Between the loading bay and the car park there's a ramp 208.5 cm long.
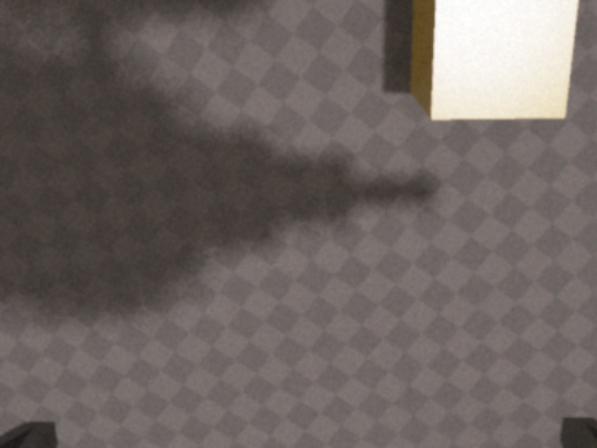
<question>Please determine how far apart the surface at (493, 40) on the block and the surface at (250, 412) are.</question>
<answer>15 cm</answer>
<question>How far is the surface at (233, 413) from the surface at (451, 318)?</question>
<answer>8.3 cm</answer>
